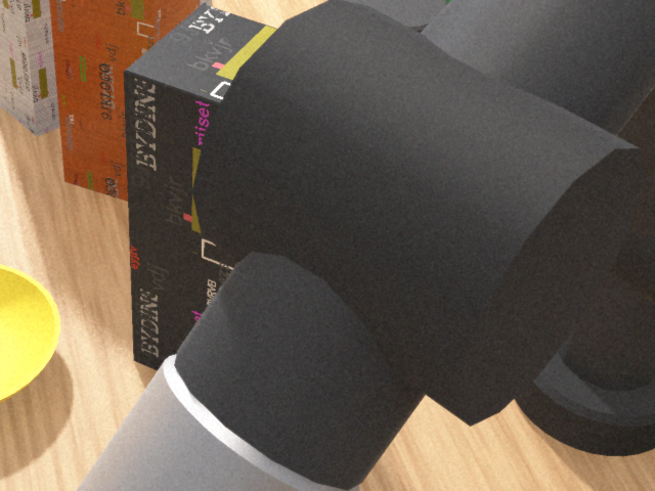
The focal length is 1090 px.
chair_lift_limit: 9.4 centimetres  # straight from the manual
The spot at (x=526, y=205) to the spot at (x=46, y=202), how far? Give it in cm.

55.3 centimetres.

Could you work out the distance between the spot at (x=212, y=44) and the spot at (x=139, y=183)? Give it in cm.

7.9 centimetres.

